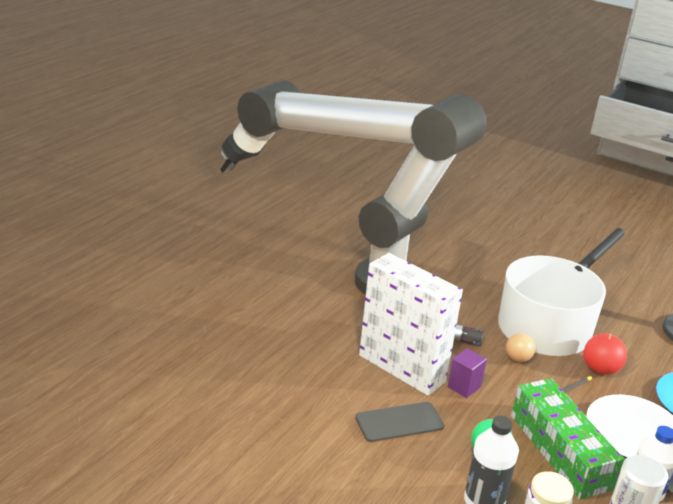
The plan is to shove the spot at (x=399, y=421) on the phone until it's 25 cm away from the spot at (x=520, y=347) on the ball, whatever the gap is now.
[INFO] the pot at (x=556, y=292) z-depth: 190 cm
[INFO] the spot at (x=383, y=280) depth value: 160 cm
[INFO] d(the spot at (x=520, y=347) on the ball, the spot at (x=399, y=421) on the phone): 31 cm
